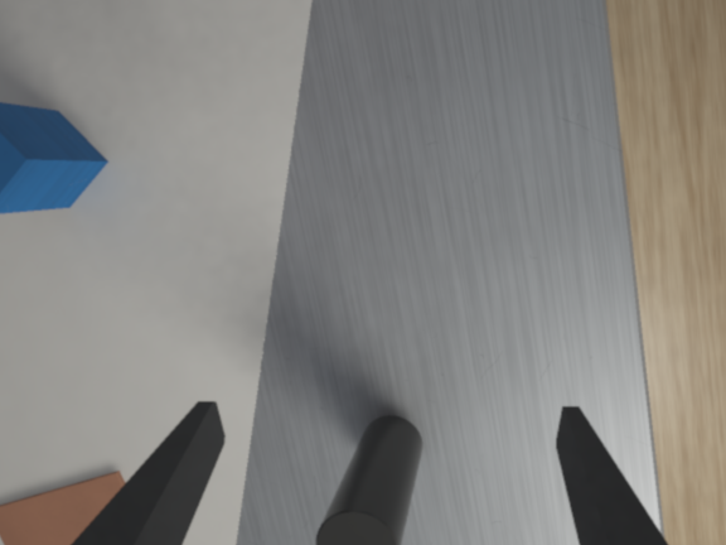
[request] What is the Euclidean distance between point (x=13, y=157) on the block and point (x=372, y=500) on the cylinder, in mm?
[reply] 181 mm.
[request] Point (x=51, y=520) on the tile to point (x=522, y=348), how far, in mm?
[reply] 258 mm.
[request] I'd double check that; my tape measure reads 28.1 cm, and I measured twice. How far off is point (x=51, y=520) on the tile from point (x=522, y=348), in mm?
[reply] 281 mm.
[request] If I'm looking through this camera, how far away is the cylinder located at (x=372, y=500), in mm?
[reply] 197 mm.
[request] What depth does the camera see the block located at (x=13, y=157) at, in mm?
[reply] 227 mm.
